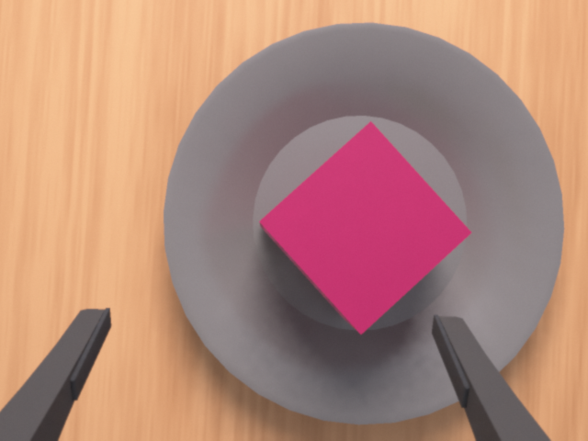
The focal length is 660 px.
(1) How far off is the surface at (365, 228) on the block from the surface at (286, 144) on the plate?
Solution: 0.071 metres
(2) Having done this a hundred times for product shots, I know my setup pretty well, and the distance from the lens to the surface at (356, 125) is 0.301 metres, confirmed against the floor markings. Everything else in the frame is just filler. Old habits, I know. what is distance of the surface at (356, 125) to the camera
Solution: 0.301 metres
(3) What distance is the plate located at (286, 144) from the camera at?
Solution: 0.299 metres
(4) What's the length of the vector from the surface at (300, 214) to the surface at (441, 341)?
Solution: 0.111 metres
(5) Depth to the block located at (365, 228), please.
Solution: 0.243 metres
